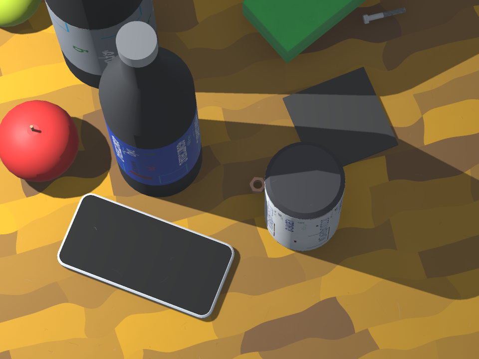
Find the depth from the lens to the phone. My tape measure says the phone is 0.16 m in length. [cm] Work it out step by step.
Actual size ~ 16.0 cm, as given
Edge pixels: (69, 226), (223, 284)
Apparent size = sqrt((223 - 69)**2 + (284 - 226)**2) = 165 px
Focal length ~ 1750 px
Depth = focal length * actual size / apparent size = 1750 * 16.0 / 165 = 169.7 cm
